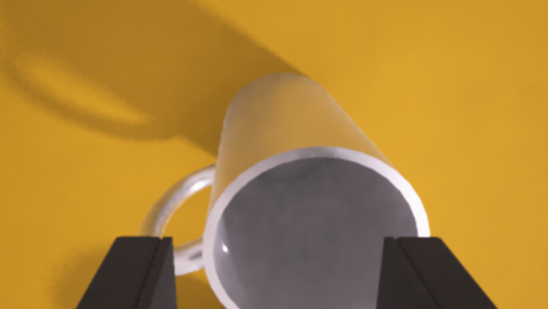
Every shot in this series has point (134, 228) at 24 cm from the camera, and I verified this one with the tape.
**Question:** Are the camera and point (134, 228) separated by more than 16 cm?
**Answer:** Yes.

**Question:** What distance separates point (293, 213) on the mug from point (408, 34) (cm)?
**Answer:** 11 cm.

